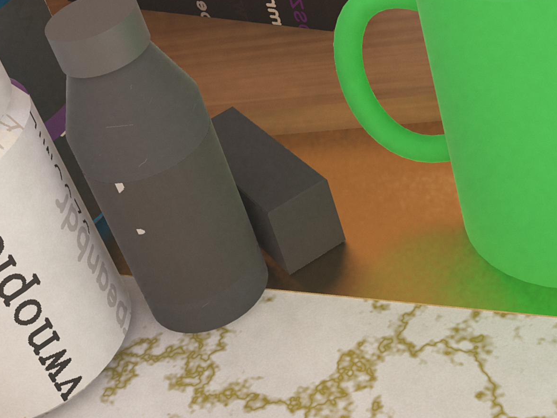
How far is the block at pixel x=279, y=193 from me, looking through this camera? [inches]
14.8 in.

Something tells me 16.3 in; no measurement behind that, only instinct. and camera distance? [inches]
14.8 in.

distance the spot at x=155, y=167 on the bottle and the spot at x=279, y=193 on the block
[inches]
2.3 in.

